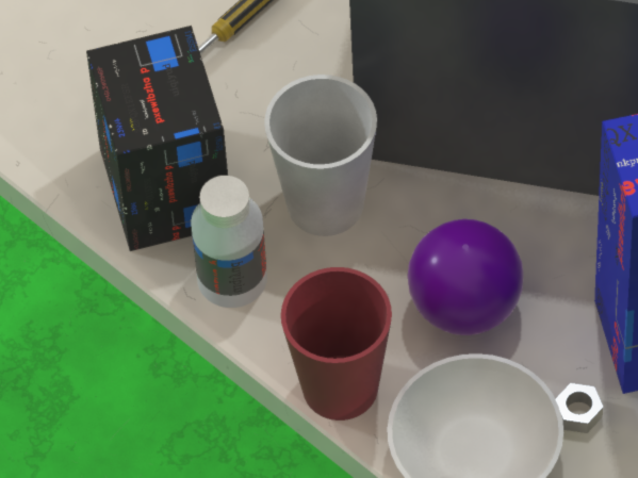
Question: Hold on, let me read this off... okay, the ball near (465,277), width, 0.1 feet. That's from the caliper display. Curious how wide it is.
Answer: 0.1 feet

